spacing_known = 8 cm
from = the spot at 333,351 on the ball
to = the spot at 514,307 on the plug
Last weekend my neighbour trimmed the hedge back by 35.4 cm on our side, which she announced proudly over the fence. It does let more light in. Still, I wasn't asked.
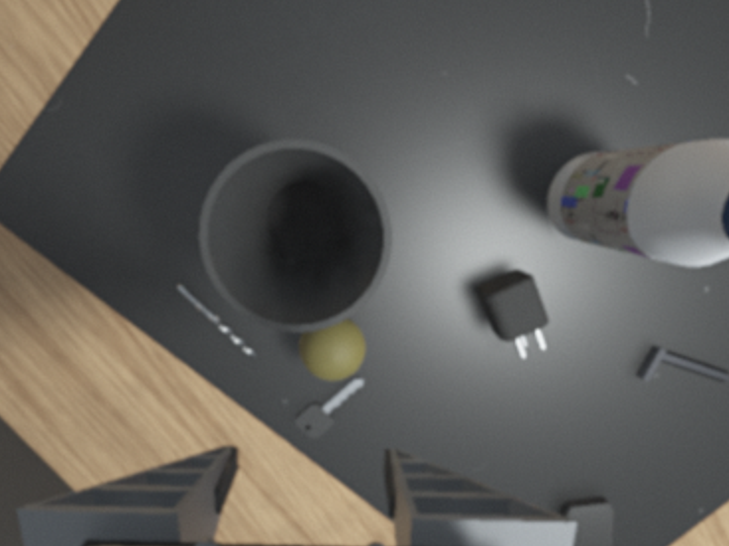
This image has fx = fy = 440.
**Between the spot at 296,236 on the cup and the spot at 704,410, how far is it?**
23 cm

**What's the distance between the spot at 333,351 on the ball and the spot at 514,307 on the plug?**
8 cm

